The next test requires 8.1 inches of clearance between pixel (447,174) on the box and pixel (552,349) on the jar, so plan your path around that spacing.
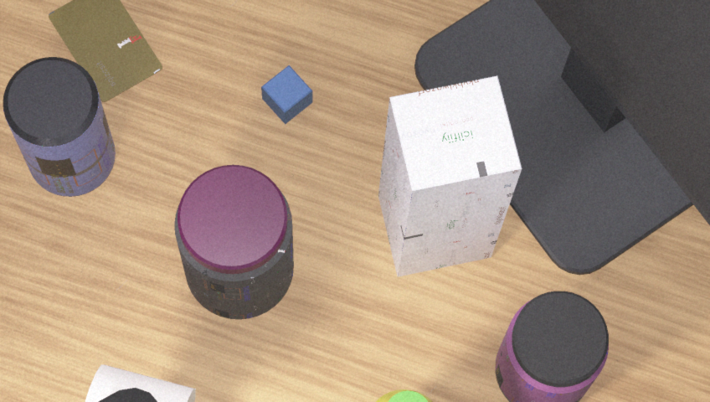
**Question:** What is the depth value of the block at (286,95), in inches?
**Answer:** 53.6 inches

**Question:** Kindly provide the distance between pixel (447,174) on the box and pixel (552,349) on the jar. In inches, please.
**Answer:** 6.1 inches

